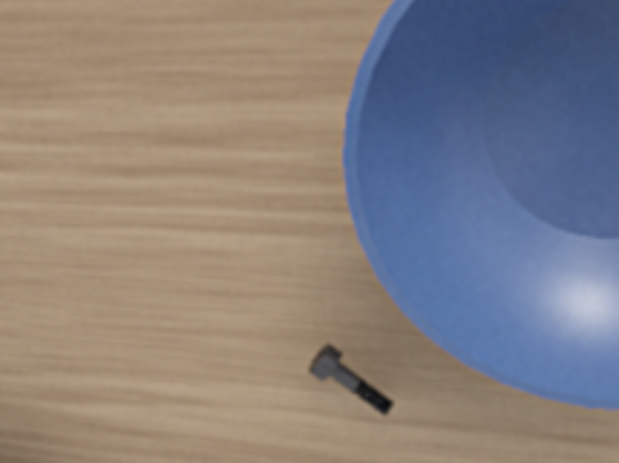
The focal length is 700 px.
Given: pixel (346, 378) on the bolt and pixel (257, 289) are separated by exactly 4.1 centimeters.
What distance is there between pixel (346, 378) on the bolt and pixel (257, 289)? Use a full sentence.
As the crow flies, pixel (346, 378) on the bolt to pixel (257, 289) is 4.1 centimeters.
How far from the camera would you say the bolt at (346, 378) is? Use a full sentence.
The distance from the camera to the bolt at (346, 378) is 22.9 centimeters.
